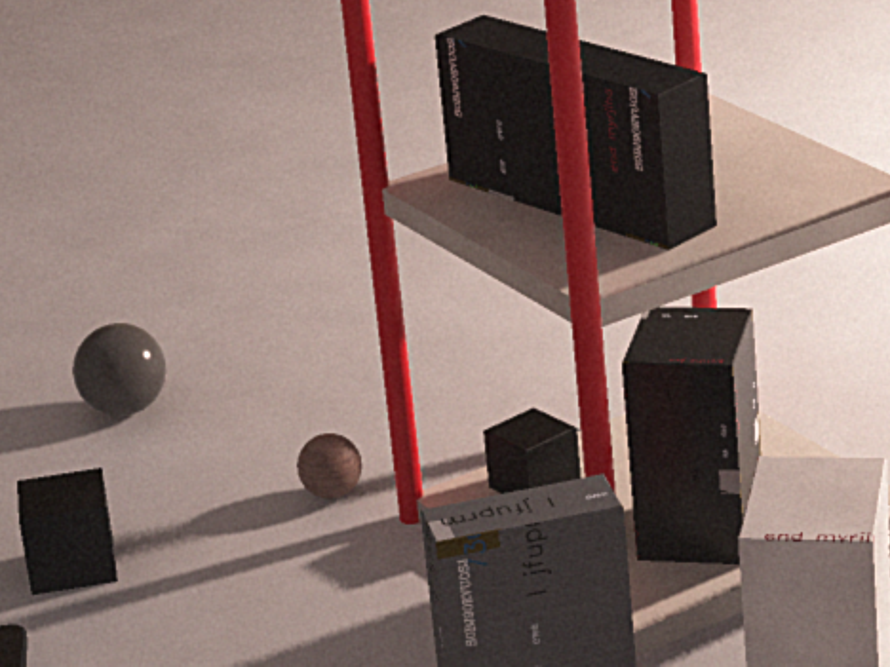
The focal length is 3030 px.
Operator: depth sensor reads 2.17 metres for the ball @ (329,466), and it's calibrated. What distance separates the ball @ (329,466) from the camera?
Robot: It's 2.17 metres, as stated.
